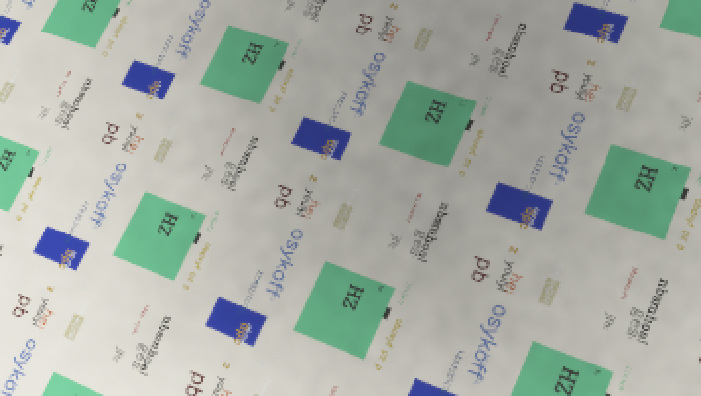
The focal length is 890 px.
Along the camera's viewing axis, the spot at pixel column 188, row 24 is 24.2 cm out.
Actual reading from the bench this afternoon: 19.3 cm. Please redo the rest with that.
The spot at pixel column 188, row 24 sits 19.3 cm from the camera.
